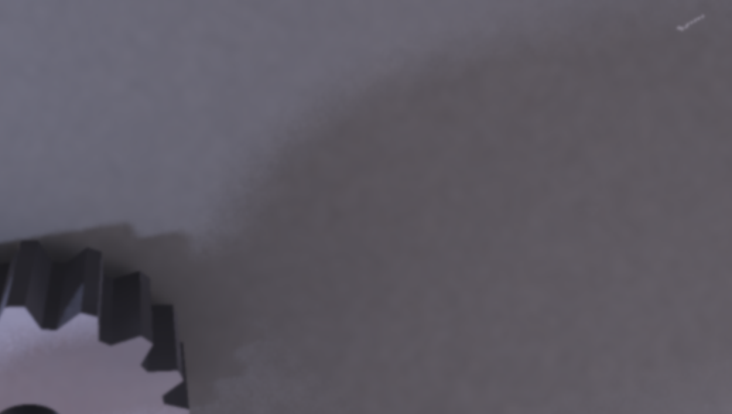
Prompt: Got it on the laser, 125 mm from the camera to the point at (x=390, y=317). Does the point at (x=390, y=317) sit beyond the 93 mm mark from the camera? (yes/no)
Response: yes

